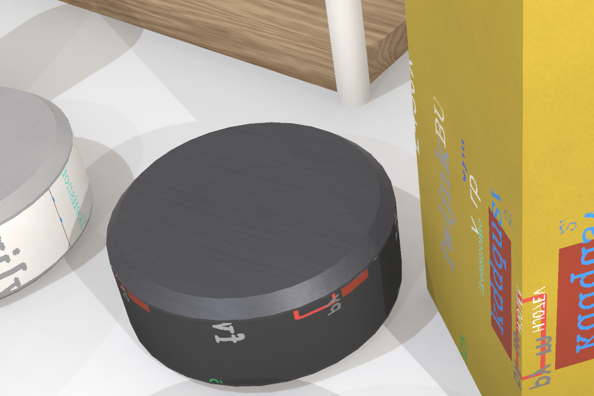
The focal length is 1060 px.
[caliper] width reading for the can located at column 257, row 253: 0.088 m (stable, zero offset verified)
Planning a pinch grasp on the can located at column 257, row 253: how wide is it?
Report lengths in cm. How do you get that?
Real size = 8.8 cm (from the question)
No estimate is needed, so the answer is 8.8 cm.
